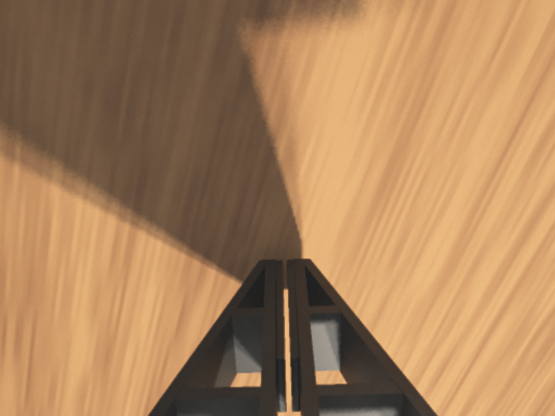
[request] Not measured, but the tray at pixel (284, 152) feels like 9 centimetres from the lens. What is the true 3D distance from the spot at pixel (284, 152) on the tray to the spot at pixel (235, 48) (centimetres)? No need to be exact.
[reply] 2
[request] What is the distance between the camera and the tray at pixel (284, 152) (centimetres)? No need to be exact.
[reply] 11
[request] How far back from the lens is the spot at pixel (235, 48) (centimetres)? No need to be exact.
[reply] 10
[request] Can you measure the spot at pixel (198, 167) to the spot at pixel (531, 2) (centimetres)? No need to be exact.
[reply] 7
